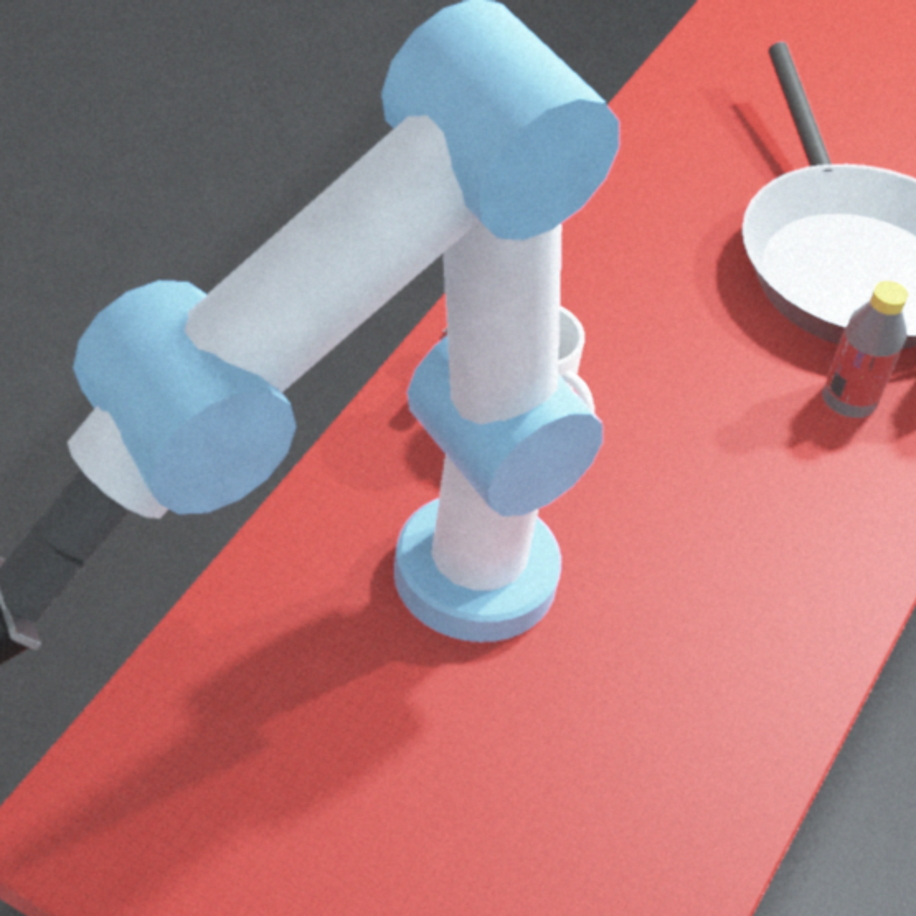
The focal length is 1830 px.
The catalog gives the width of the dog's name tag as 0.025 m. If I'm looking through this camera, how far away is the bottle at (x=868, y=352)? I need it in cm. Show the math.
Physical size ≈ 4.9 cm
Edges: (842, 337), (896, 359)
Size in pixels = √((896 - 842)² + (359 - 337)²) = 58 px
Distance = focal length × physical size / size in pixels = 1830 × 4.9 / 58 = 154.6 cm
